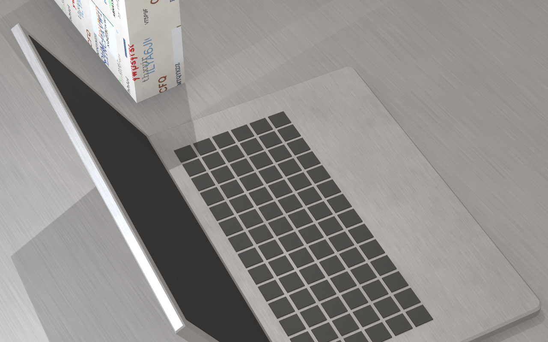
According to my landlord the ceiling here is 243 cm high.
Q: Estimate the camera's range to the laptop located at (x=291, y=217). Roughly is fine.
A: 104 cm
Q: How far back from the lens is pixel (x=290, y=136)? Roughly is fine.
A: 110 cm
